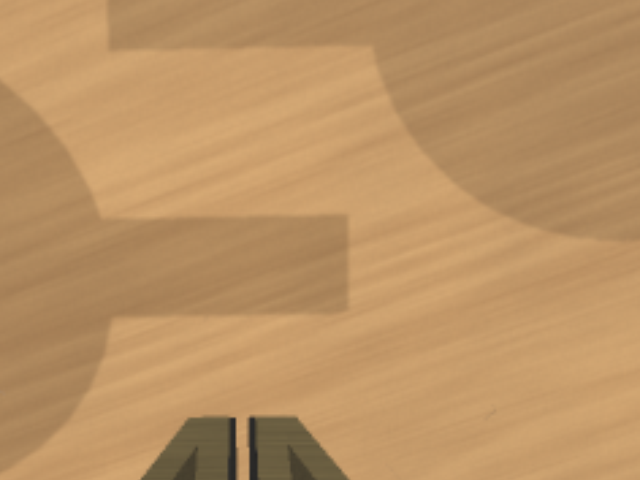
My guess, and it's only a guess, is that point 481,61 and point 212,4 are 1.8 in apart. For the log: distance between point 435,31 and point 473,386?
Approx. 2.2 in.
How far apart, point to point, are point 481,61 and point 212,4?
Approx. 1.5 in.
